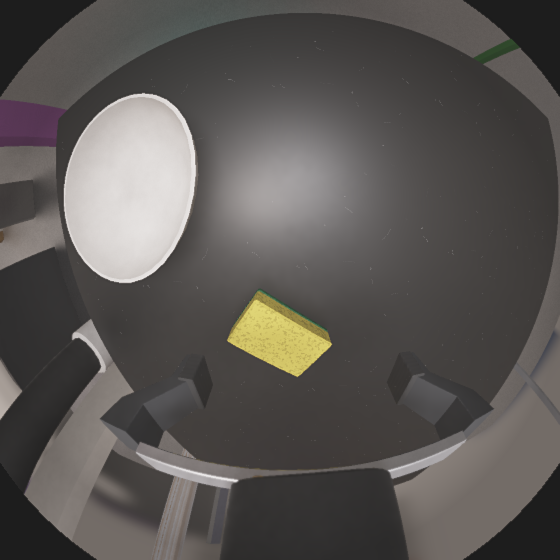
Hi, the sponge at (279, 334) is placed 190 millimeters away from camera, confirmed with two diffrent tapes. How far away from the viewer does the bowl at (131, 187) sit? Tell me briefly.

In camera coordinates, the bowl at (131, 187) has a depth of 163 millimeters.

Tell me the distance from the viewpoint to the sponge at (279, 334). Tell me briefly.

The sponge at (279, 334) sits 190 millimeters from the camera.

